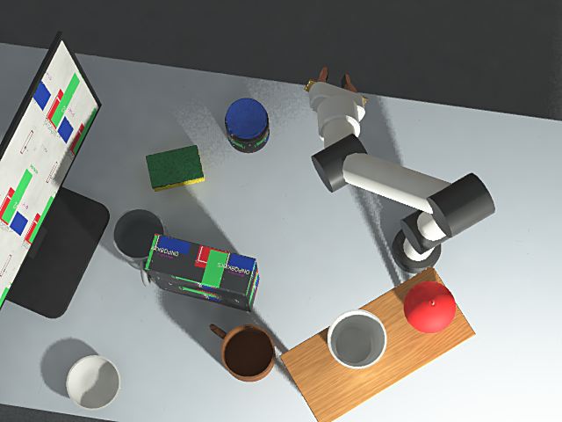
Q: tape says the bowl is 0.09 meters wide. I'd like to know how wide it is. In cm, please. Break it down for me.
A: True size: about 9.0 cm, as given
Answer: 9.0 cm
